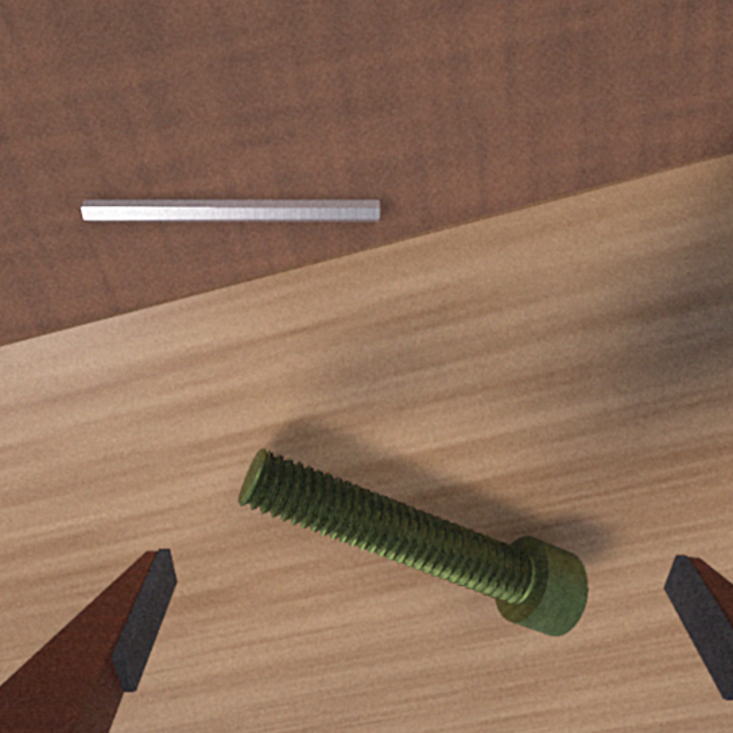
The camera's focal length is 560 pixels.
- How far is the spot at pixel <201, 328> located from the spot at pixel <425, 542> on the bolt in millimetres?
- 79 mm.
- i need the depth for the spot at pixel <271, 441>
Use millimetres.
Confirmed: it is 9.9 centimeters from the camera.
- 99 mm.
